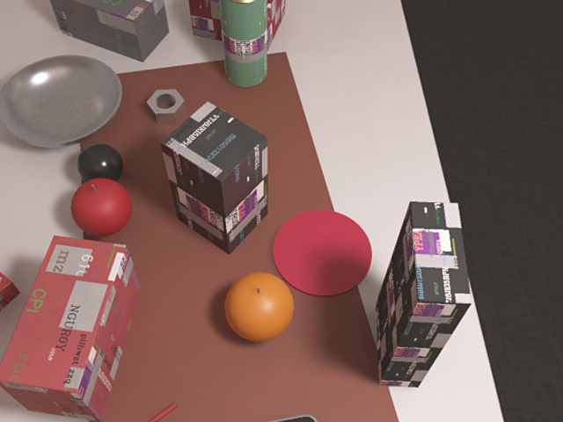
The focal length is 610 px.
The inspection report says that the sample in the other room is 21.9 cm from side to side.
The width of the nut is 4.3 cm.
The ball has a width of 4.6 cm.
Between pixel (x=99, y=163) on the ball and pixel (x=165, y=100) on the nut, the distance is 13.9 cm.
